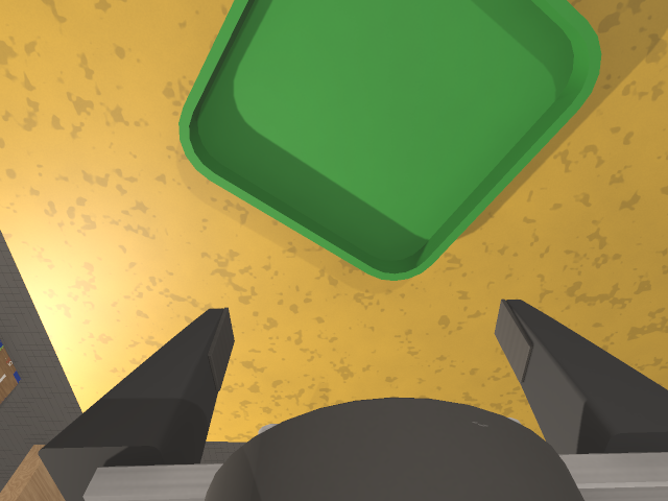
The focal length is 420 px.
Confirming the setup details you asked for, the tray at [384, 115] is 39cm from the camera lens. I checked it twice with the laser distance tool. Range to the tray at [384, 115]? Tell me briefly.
39cm, going by the figure you gave.
